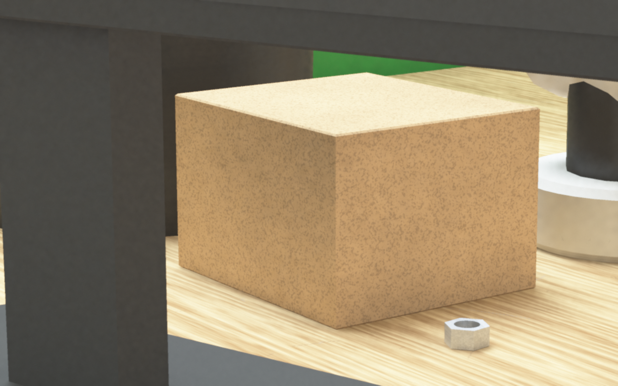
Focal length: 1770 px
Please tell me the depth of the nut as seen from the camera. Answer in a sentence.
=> I'd say 27.6 inches.
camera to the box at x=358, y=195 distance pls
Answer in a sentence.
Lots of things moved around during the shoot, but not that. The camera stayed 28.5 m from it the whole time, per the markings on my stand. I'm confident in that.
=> About 28.5 inches, going by the photo. Is 28.5 m a typo?
